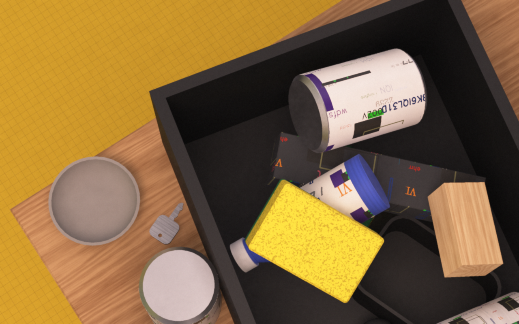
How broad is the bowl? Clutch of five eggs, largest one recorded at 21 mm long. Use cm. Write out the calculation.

Depth ≈ 125.1 cm
Opposite edges: (48, 200), (139, 200)
Size in the image = 139 - 48 = 91 px
Focal length ≈ 1240 px
Physical size = depth * size in the image / focal length = 125.1 * 91 / 1240 = 9.2 cm
